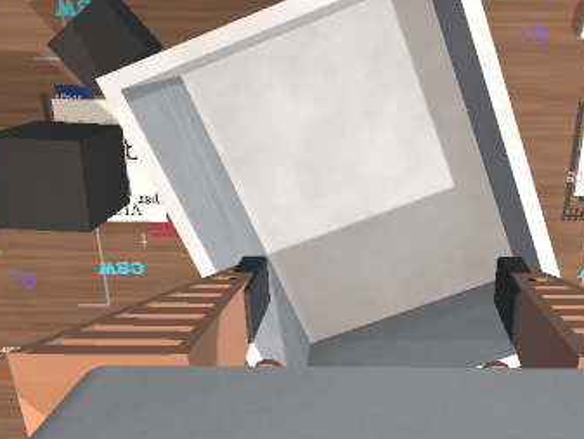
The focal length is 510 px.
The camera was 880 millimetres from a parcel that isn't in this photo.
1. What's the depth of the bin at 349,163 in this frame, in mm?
299 millimetres.
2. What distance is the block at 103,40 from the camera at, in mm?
273 millimetres.
